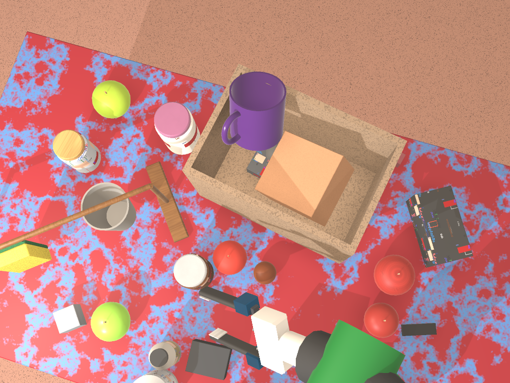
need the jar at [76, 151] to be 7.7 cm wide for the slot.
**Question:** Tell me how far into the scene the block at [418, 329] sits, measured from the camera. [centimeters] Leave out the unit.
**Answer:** 108.8

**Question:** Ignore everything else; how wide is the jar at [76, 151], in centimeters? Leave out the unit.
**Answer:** 5.8

